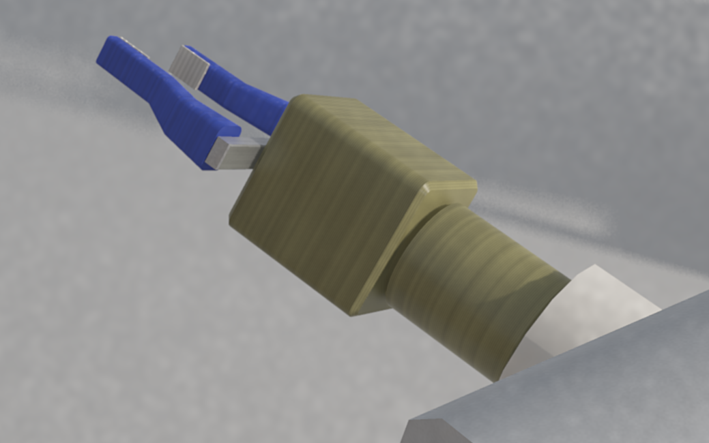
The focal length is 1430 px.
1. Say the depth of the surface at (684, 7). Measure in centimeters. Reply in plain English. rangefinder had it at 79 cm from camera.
No need to estimate: it's 79 cm.
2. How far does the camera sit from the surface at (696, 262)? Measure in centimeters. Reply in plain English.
The camera is 65.5 cm from the surface at (696, 262).
